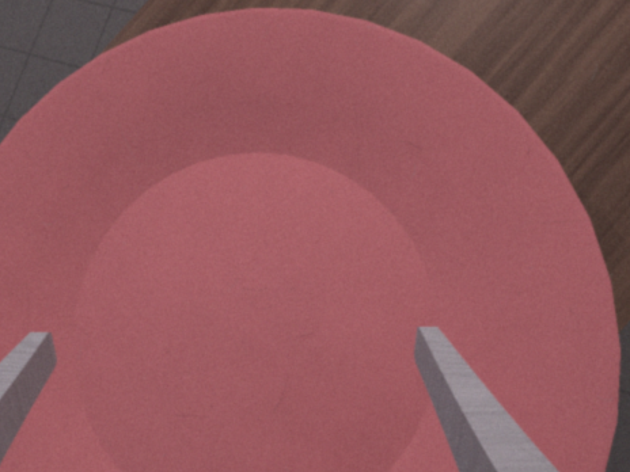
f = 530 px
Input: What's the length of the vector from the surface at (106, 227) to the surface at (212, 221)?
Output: approx. 0.048 m
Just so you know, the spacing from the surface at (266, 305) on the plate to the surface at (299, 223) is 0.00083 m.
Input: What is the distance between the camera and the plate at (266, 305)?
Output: approx. 0.218 m
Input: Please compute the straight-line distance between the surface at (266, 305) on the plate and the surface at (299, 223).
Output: That 0.00083 m doesn't fit this picture. I'd estimate 0.037 m.
